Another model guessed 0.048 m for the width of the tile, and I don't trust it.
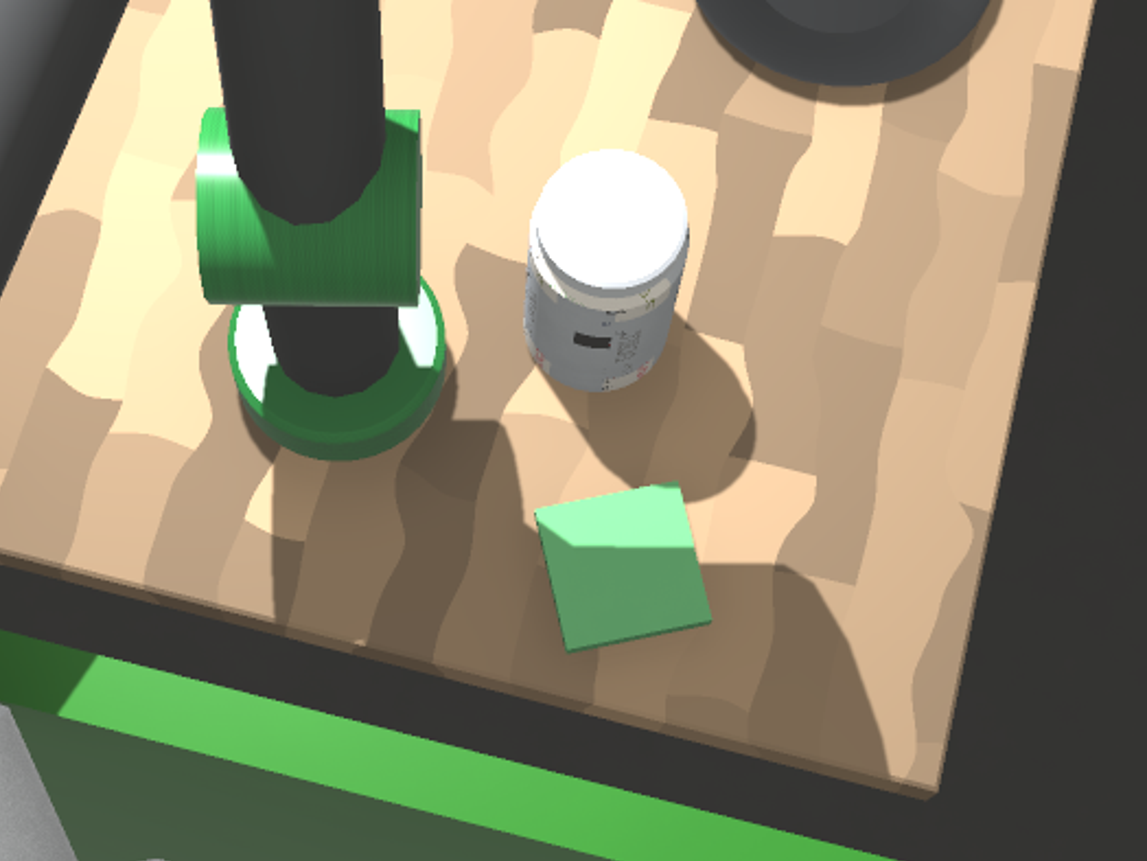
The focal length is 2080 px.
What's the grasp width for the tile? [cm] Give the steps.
Depth ≈ 95.2 cm
Edges: (550, 581), (694, 552)
Apparent size = √((694 - 550)² + (581 - 552)²) = 147 px
Actual size = depth · apparent size / focal length = 95.2 · 147 / 2080 = 6.7 cm
